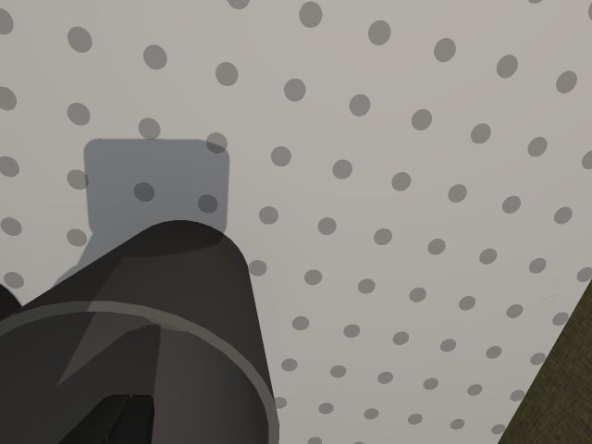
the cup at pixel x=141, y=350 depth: 17 centimeters.
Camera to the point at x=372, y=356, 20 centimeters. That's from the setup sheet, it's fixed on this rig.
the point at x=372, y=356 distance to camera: 20 centimeters.
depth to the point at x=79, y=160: 15.3 centimeters.
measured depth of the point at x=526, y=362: 20.8 centimeters.
